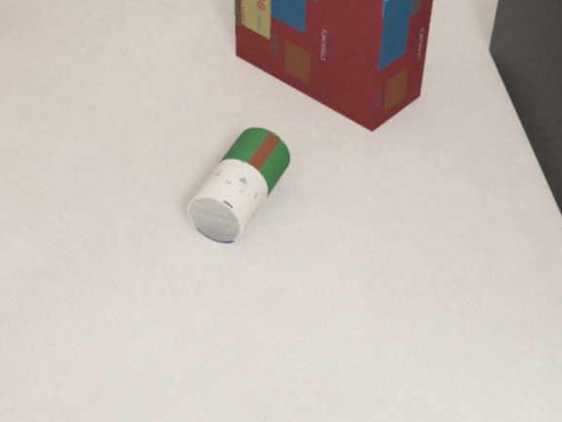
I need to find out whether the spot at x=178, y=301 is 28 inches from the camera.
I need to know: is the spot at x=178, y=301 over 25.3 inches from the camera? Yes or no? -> No.
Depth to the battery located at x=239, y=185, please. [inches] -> Estimated at 16.3 inches.
